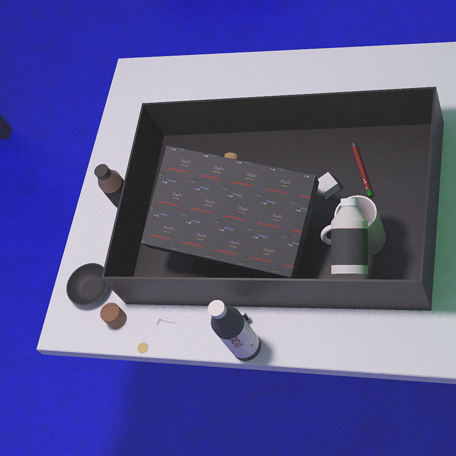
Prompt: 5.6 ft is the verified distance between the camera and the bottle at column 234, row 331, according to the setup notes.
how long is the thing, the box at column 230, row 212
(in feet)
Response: 1 ft.

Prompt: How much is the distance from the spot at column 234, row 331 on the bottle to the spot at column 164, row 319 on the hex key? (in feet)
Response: 0.8 ft.

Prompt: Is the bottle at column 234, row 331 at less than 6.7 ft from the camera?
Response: Yes.

